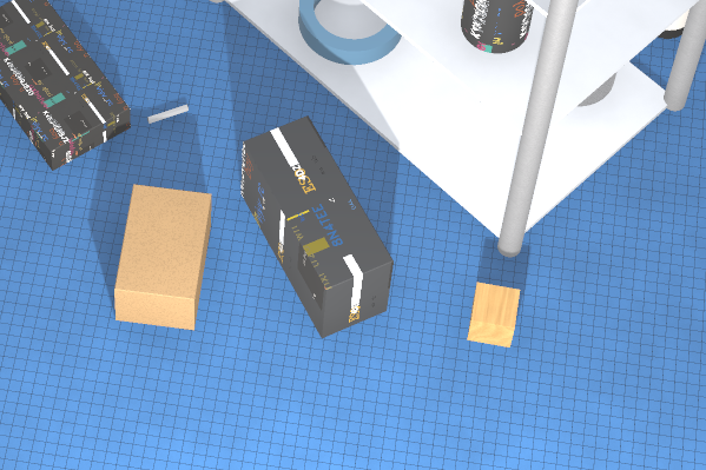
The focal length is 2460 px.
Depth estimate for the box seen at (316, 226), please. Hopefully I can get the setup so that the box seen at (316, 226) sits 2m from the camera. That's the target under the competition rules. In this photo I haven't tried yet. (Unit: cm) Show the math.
Actual size ~ 19.1 cm
Opposite edges: (264, 133), (368, 319)
Size in pixels = sqrt((368 - 264)**2 + (319 - 133)**2) = 213 px
Depth = focal length * actual size / size in pixels = 2460 * 19.1 / 213 = 220.6 cm
